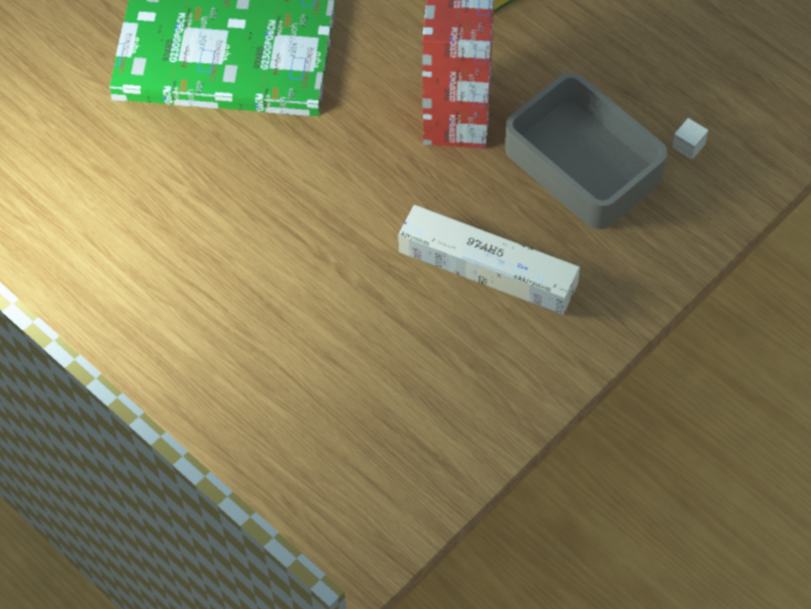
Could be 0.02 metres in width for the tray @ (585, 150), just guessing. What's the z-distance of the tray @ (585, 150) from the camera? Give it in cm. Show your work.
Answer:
Real span ~ 17.2 cm
Edge pixels: (528, 101), (641, 198)
Apparent span = sqrt((641 - 528)**2 + (198 - 101)**2) = 149 px
Focal length ~ 2000 px
Distance from the camera = focal length * real span / apparent span = 2000 * 17.2 / 149 = 230.9 cm
